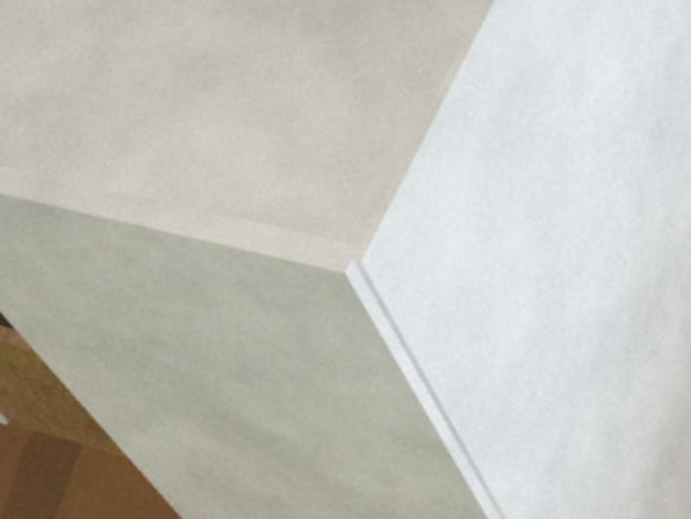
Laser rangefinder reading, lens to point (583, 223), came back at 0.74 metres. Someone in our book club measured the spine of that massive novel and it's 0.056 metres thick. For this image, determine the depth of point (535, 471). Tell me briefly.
Depth: 0.747 metres.

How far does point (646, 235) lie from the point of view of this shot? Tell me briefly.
0.804 metres from the camera.

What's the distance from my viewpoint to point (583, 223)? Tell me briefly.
0.74 metres.

